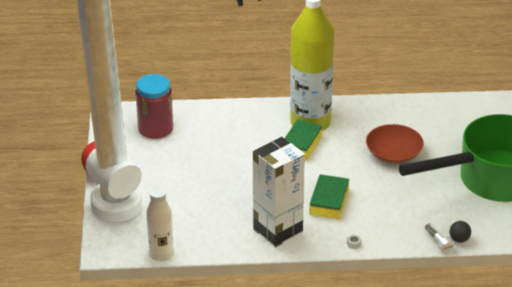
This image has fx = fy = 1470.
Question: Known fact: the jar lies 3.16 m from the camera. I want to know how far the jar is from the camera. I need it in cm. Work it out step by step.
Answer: Depth ~ 316.0 cm, as given
There's nothing to calculate: the depth is 316.0 cm.
